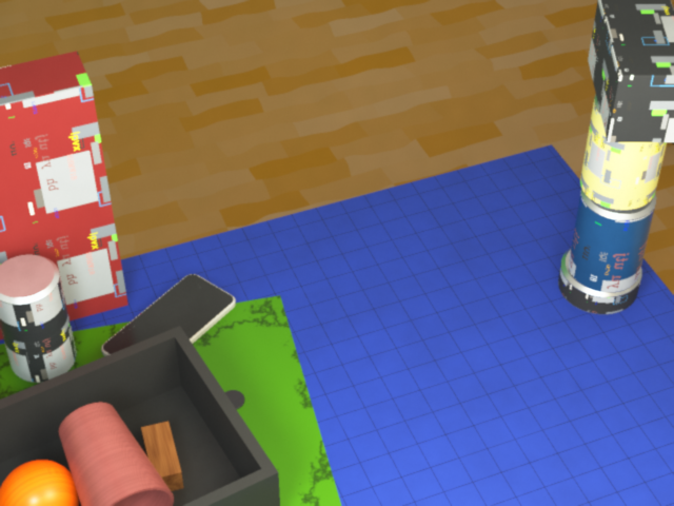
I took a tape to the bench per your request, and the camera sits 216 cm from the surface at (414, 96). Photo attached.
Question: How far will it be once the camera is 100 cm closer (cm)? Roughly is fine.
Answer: 116

